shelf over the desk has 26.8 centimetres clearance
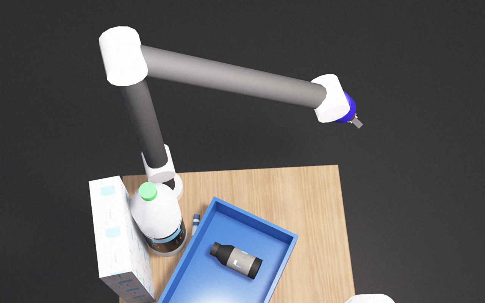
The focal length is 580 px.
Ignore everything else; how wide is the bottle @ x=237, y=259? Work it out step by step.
Distance ≈ 123.9 cm
Edge pixels: (230, 268), (239, 249)
Span in pixels = sqrt((239 - 230)^2 + (268 - 249)^2) = 21 px
Physical span = distance * span in pixels / focal length = 123.9 * 21 / 580 = 4.5 cm
